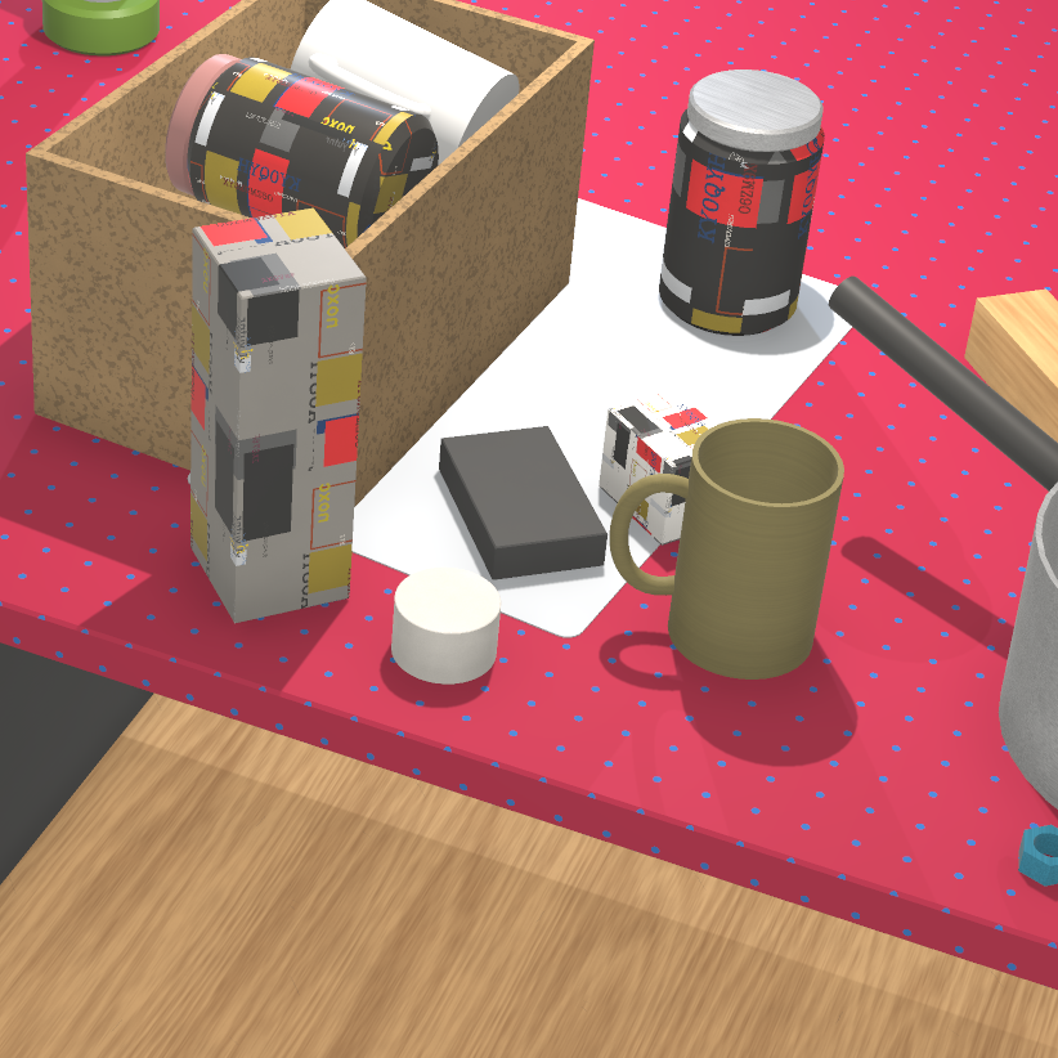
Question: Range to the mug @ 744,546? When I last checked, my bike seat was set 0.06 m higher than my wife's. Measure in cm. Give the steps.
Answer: Real size ≈ 11.1 cm
Opposite edges: (612, 522), (827, 562)
Apparent size = √((827 − 612)² + (562 − 522)²) = 219 px
Focal length ≈ 2660 px
Depth = focal length × real size / apparent size = 2660 × 11.1 / 219 = 134.8 cm
